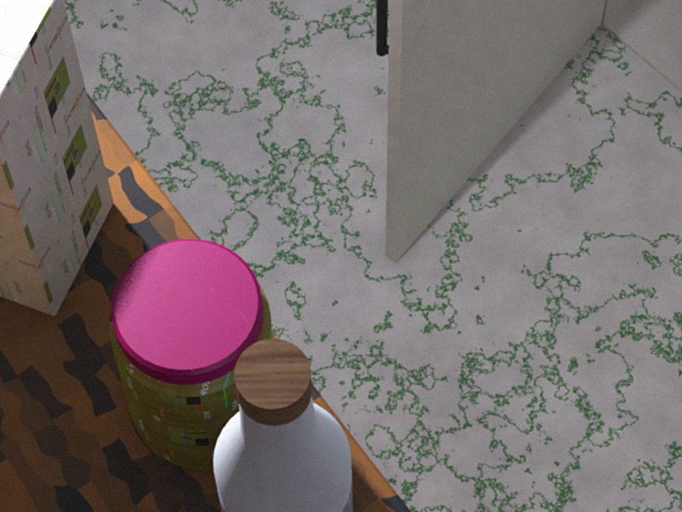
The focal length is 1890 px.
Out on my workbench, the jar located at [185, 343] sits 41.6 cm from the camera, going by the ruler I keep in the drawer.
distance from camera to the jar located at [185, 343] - 41.6 cm
